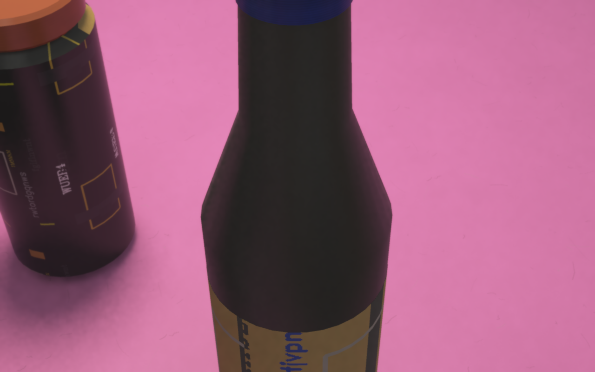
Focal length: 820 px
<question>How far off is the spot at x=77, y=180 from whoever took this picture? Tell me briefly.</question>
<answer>Looks like 14.8 inches.</answer>
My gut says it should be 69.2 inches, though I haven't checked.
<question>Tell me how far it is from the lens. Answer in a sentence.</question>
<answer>I'd estimate 14.8 inches.</answer>
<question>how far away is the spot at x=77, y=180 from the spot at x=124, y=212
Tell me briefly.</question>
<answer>Roughly 1.7 inches.</answer>
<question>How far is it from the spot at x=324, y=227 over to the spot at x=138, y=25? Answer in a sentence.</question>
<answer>It comes to 16 inches.</answer>
